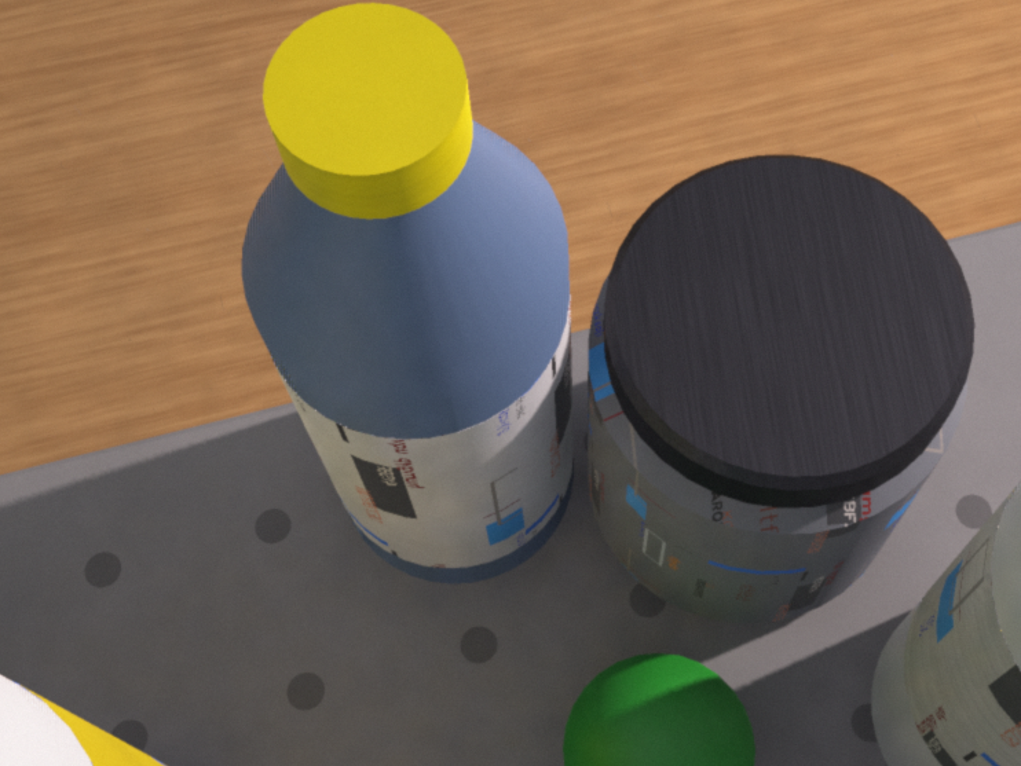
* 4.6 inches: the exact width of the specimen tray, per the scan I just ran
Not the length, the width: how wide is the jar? 2.9 inches
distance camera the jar 11 inches
